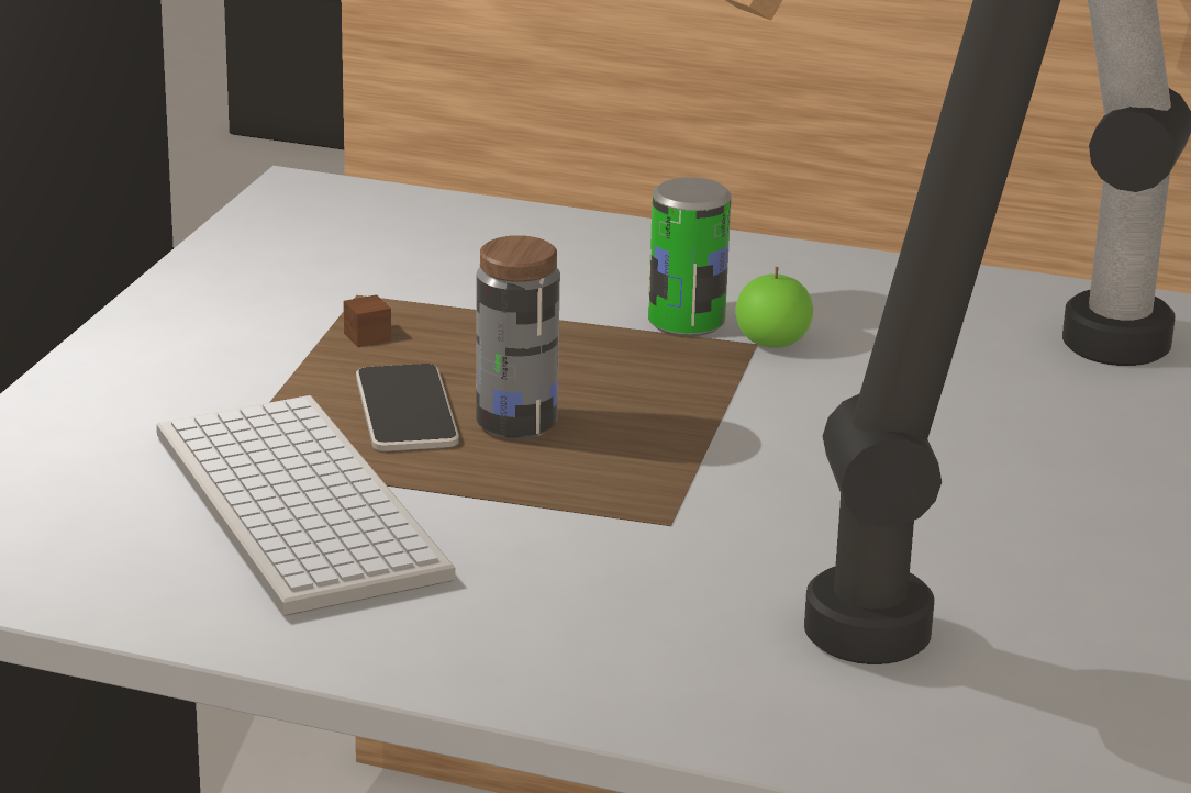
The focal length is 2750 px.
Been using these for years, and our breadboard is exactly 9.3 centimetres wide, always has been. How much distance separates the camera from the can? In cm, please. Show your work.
Physical size ≈ 6.4 cm
Edge pixels: (650, 254), (727, 258)
Apparent size = √((727 - 650)² + (258 - 254)²) = 77 px
Depth = focal length · physical size / apparent size = 2750 · 6.4 / 77 = 228.6 cm
